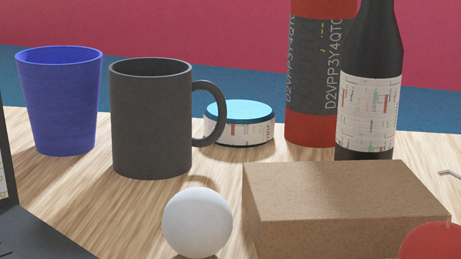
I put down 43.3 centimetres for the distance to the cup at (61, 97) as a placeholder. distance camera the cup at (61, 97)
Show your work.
Real span ≈ 7.5 cm
Endpoints: (25, 101), (98, 101)
Apparent span = 98 − 25 = 73 px
Focal length ≈ 680 px
Distance = focal length × real span / apparent span = 680 × 7.5 / 73 = 69.9 cm
